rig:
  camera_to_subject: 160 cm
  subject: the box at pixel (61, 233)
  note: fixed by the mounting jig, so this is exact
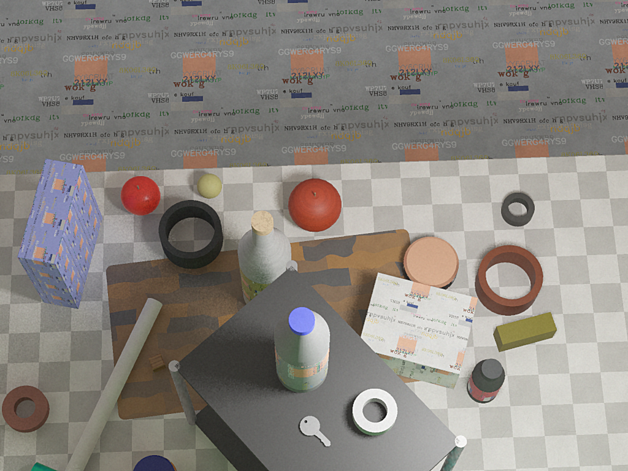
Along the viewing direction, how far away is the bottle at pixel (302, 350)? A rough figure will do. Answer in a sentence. That's 132 cm.
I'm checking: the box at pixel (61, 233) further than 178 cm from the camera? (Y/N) N
